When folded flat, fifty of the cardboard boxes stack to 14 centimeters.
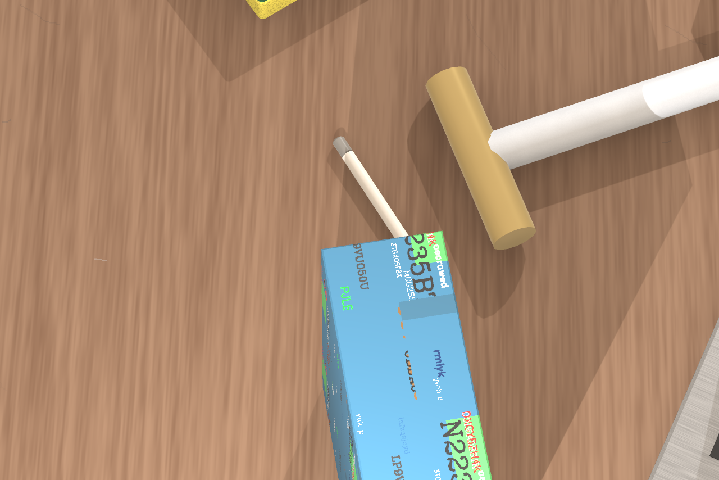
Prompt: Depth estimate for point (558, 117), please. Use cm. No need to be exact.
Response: Roughly 124 centimeters

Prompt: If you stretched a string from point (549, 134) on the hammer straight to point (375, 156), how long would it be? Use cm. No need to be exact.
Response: Roughly 10 centimeters

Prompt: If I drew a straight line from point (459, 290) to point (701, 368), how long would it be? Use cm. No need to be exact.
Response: Roughly 15 centimeters

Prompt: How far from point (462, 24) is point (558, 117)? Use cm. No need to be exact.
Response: Roughly 10 centimeters

